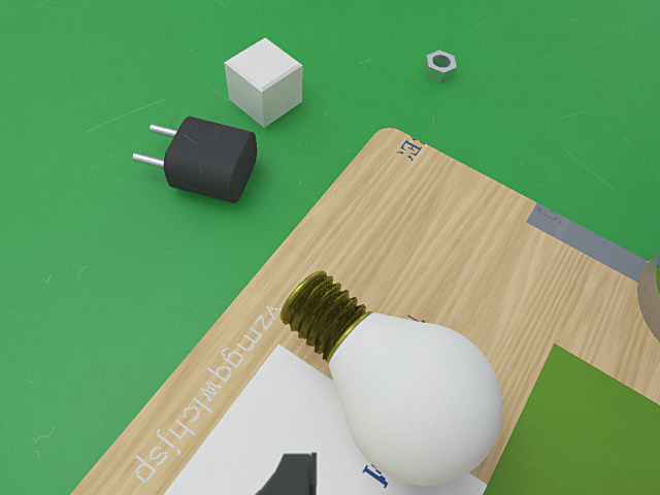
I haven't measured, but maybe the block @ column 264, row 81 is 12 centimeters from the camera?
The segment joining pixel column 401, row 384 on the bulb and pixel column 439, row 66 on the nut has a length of 21.6 centimeters.
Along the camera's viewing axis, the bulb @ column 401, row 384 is 16.7 centimeters out.
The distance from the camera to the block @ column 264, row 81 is 26.5 centimeters.
